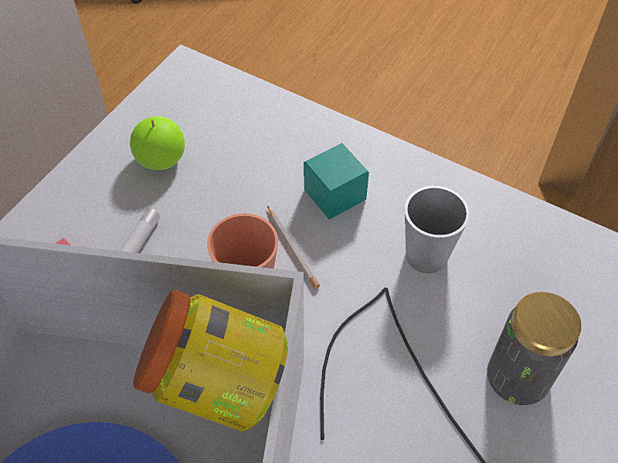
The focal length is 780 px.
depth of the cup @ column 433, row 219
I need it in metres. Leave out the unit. 0.856
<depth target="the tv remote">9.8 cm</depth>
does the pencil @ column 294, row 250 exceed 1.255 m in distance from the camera no
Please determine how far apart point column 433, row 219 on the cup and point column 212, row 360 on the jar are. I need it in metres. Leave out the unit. 0.372
